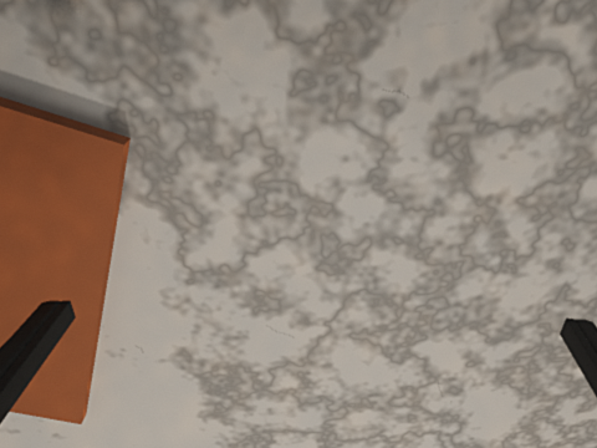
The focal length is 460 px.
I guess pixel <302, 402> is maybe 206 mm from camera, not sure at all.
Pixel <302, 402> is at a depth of 157 mm.
